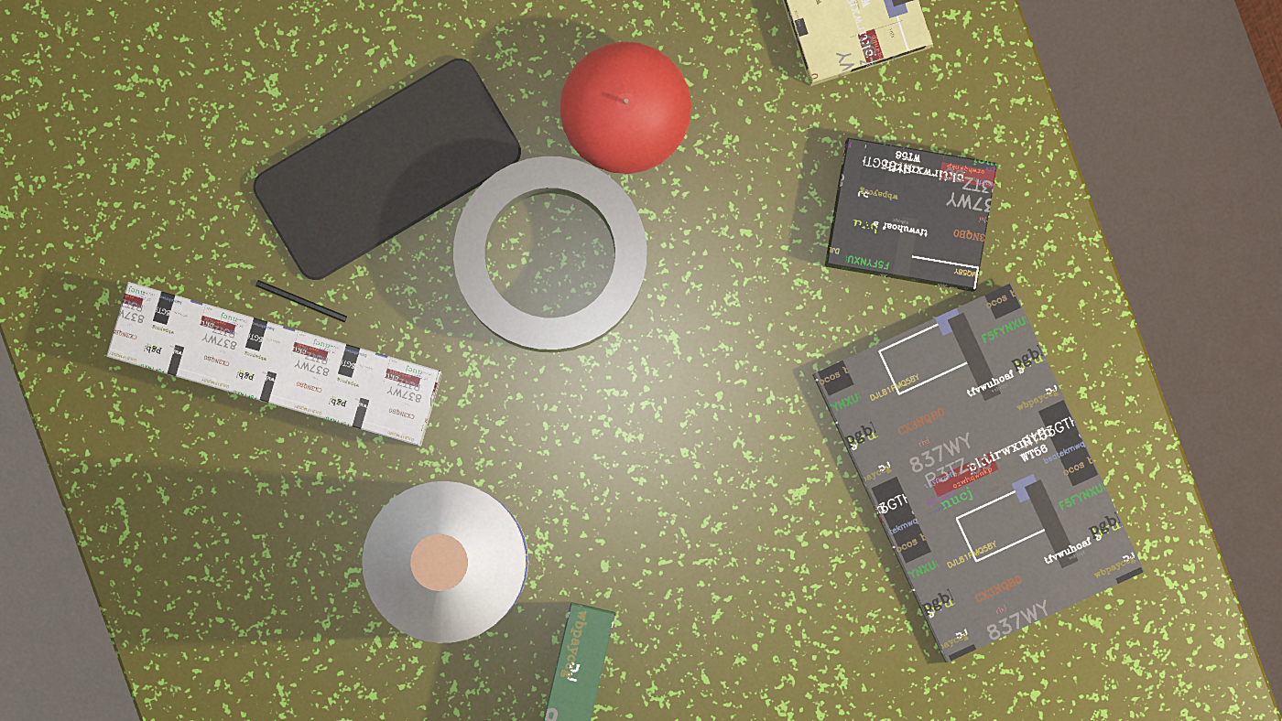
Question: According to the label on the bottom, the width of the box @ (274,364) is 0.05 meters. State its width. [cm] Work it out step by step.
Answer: Actual span ≈ 5.0 cm (given)
There's nothing to calculate: the width is 5.0 cm.
